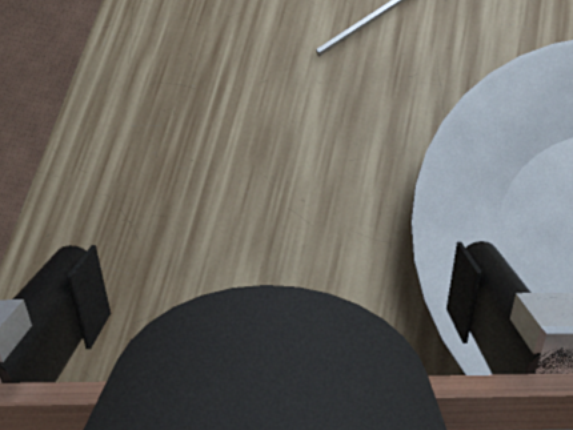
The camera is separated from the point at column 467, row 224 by 22 centimetres.
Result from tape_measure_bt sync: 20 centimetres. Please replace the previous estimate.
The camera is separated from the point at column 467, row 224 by 20 centimetres.
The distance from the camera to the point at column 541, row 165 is 21 centimetres.
